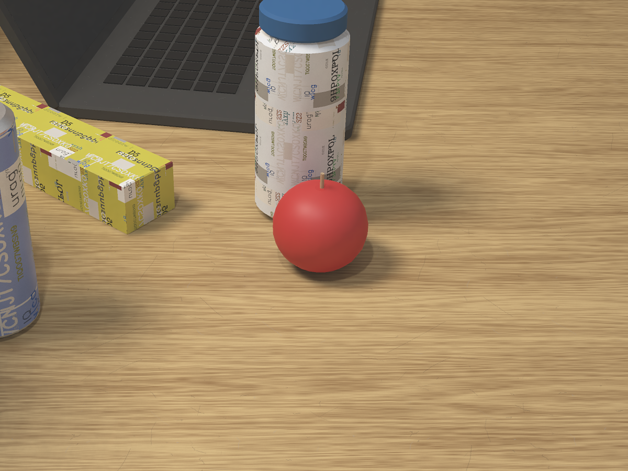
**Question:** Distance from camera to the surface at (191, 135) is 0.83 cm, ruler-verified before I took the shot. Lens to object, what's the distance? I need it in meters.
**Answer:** About 0.829 m, going by the photo. Is 0.83 cm a typo?

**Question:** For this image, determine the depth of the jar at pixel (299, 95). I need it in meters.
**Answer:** around 0.665 m

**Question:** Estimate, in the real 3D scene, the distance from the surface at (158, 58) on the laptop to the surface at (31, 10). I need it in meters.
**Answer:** around 0.122 m

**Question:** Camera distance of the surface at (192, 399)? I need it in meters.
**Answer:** around 0.574 m

